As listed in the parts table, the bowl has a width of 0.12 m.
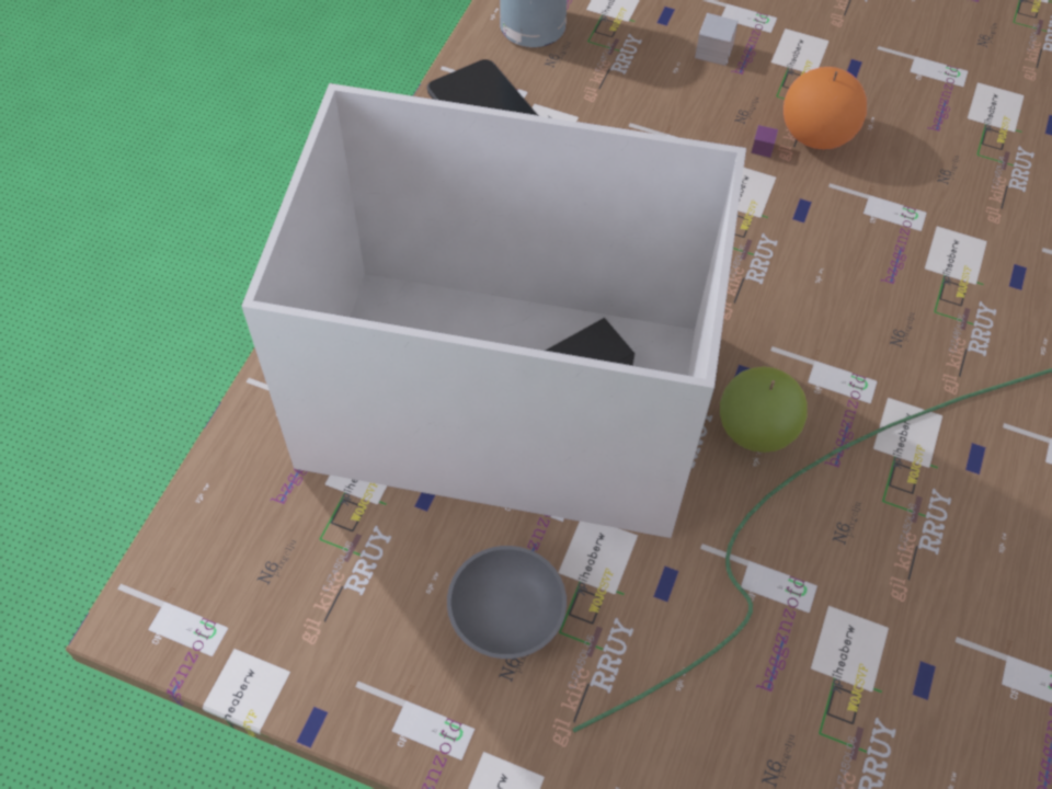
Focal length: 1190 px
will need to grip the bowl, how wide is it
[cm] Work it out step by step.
Physical size ≈ 12.0 cm (as stated)
Answer: 12.0 cm
